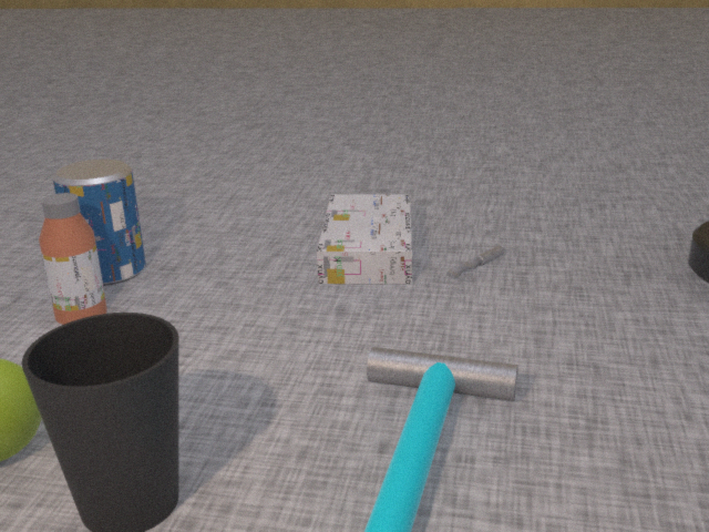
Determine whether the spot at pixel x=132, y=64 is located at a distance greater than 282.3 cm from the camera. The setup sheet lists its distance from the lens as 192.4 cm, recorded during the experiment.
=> No.
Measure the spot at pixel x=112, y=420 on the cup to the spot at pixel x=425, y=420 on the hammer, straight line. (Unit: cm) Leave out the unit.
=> 20.2
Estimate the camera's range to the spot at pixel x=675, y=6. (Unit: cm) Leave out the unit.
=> 272.6
